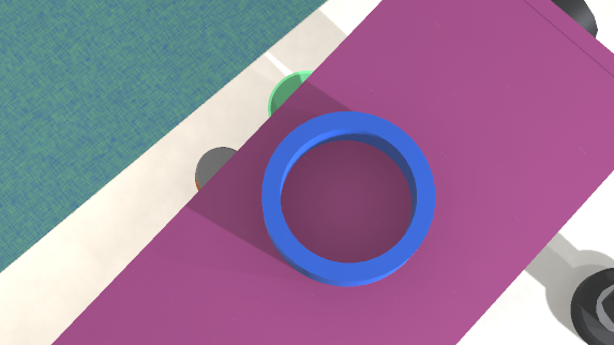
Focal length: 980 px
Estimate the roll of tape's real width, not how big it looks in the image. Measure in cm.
9.5
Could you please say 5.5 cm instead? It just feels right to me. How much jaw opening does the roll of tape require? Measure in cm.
9.5
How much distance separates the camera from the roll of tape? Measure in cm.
55.4
